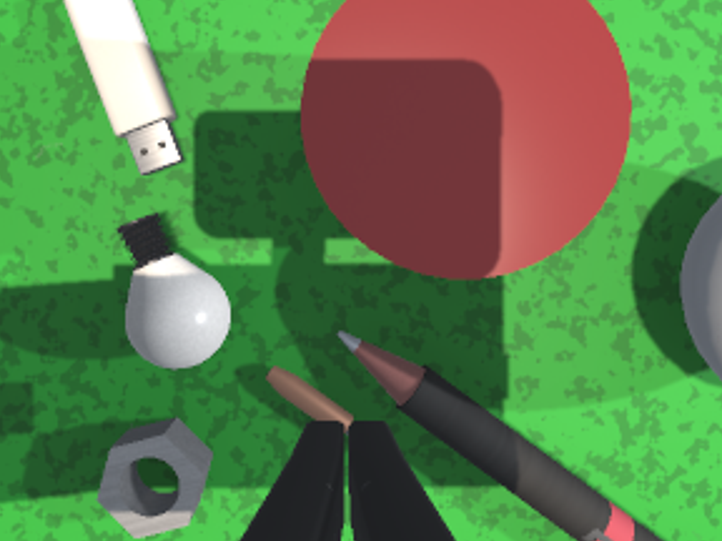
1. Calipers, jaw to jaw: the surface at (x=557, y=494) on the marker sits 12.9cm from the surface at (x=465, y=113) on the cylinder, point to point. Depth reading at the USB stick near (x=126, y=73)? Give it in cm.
17.2
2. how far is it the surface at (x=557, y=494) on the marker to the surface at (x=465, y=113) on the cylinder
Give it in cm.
12.9
